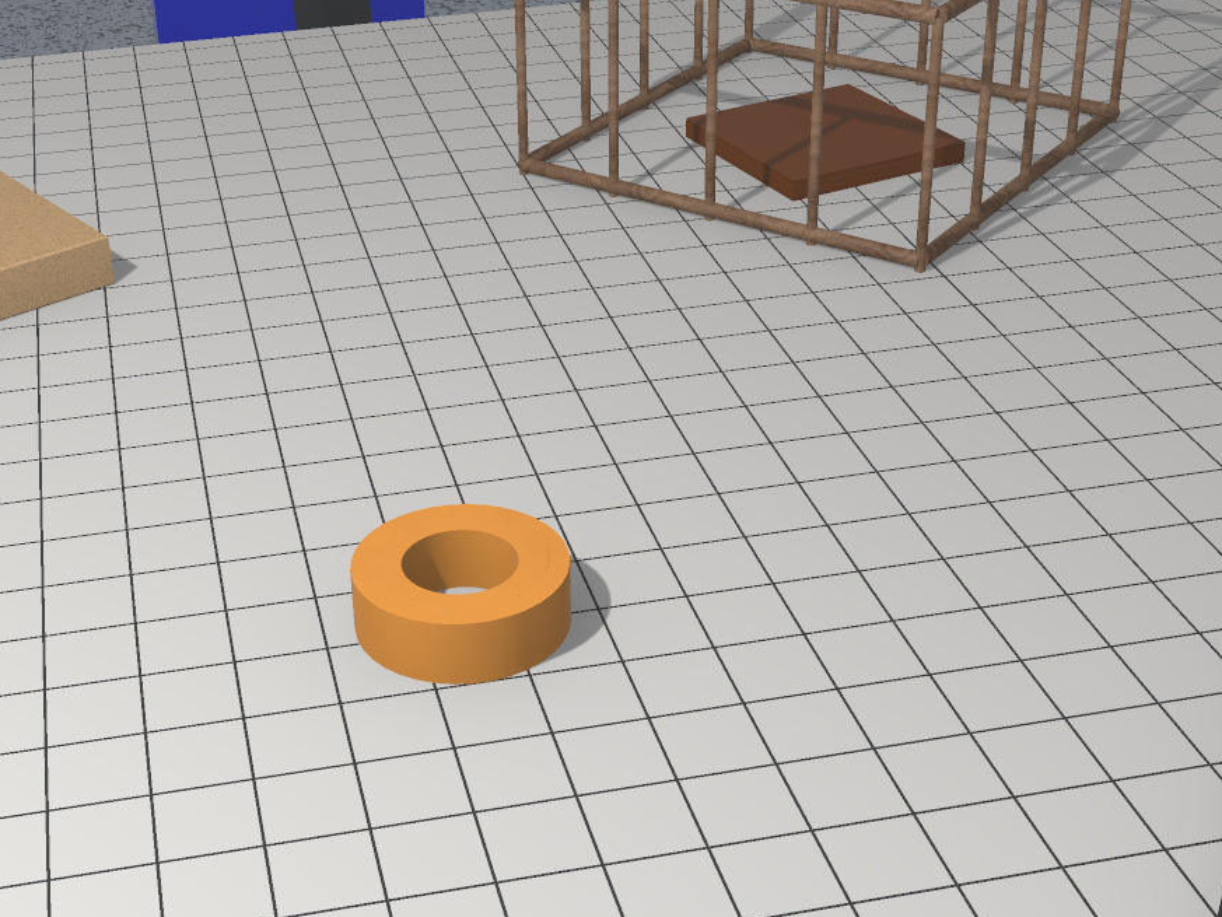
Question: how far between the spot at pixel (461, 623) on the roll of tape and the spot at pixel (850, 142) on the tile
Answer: 39 centimeters.

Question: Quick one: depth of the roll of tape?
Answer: 51.6 centimeters.

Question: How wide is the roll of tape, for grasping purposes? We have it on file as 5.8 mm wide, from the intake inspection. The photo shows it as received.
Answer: I think there's been a mix-up: it looks like 5.8 centimeters, not 5.8 mm.

